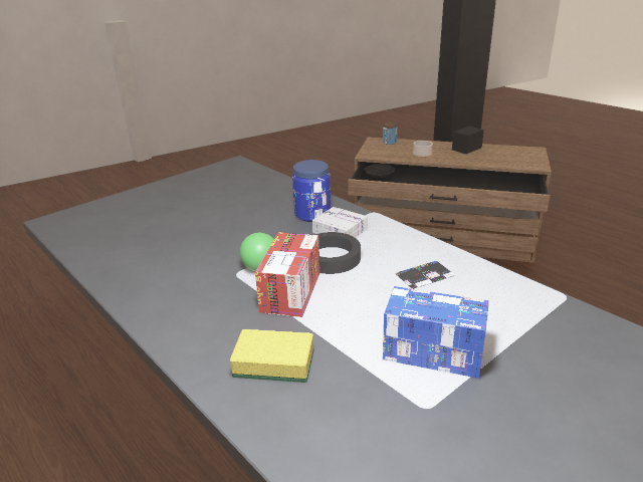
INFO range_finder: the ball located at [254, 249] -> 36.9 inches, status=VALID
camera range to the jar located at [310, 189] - 43.4 inches.
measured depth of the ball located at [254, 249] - 36.9 inches.
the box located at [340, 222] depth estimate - 42.3 inches.
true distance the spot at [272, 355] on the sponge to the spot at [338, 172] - 124.8 inches.
